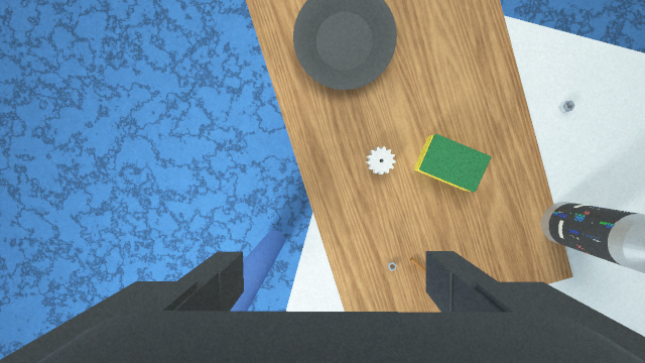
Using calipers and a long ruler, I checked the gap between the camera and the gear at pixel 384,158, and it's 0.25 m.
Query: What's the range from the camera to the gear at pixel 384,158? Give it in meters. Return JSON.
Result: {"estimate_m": 0.25}
